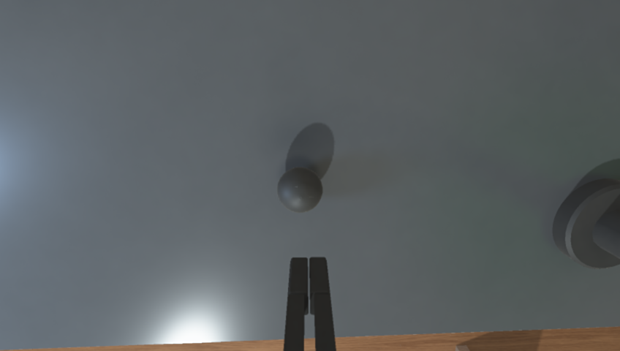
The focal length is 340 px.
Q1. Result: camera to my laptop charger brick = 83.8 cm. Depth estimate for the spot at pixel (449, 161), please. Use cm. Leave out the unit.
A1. 32.1

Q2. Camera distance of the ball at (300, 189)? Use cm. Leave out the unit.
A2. 27.9

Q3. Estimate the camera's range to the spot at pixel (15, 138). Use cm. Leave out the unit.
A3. 29.2

